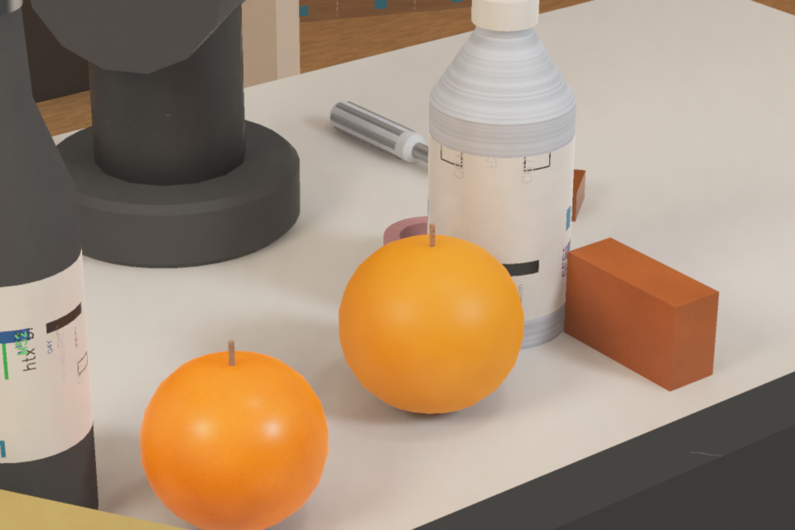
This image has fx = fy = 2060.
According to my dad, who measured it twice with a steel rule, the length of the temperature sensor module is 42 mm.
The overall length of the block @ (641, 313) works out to 79 mm.
